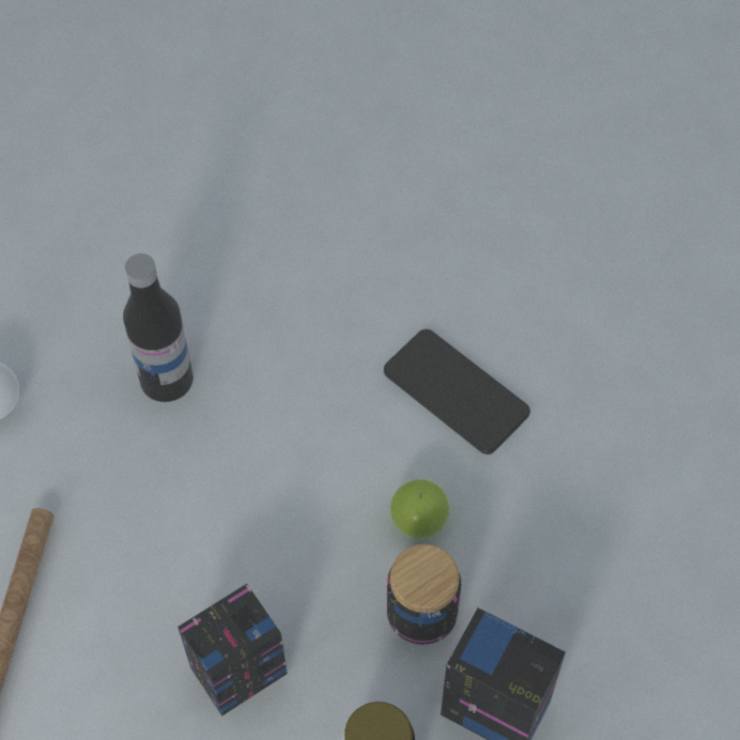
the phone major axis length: 16 cm
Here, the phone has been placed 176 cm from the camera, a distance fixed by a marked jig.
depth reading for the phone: 176 cm
